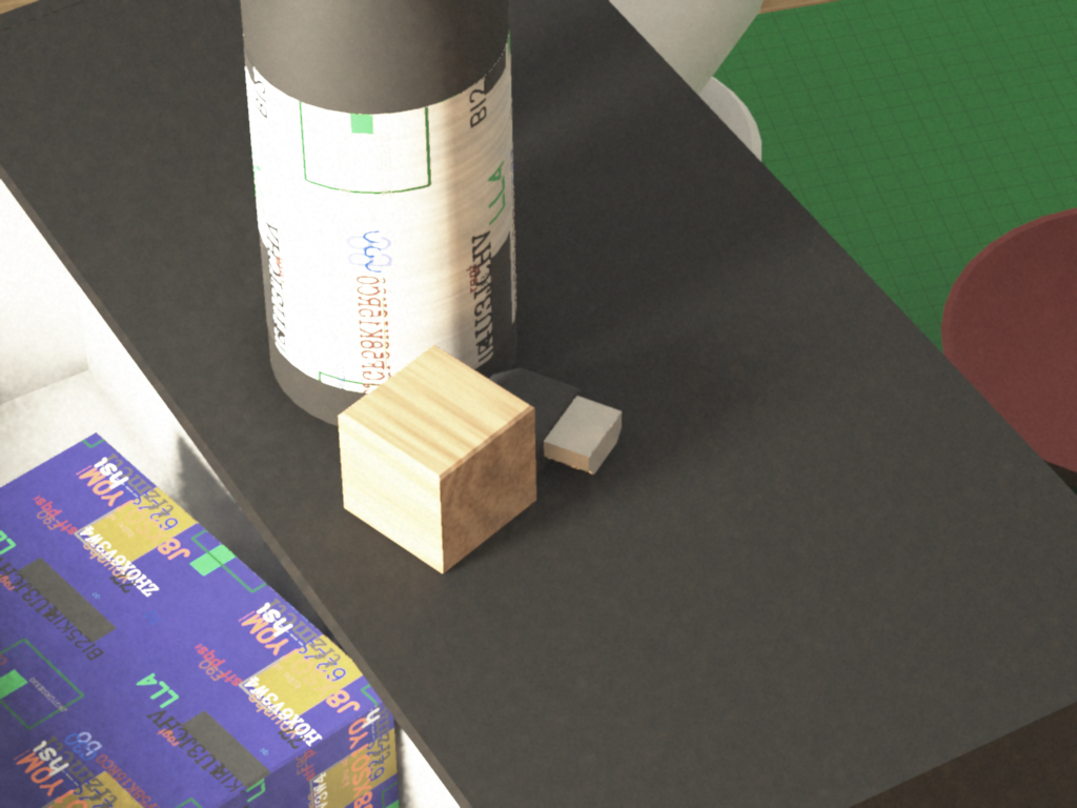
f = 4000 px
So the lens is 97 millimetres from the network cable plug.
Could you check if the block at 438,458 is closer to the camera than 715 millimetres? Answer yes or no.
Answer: No
